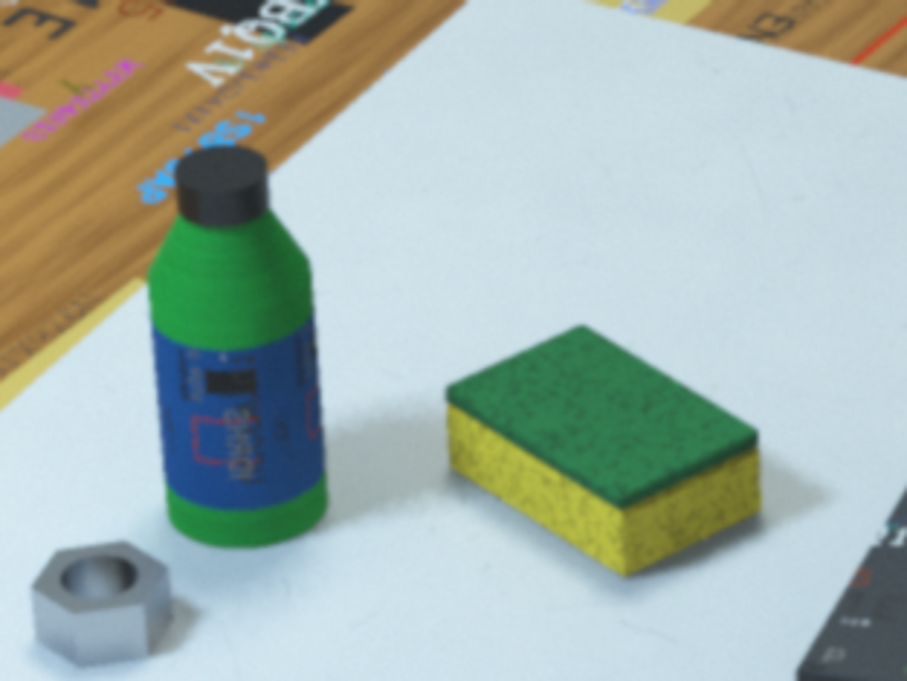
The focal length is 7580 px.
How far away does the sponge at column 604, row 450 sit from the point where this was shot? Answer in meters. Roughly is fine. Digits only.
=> 2.4
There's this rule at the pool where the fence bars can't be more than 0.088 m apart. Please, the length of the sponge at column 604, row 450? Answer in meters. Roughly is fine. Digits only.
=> 0.1
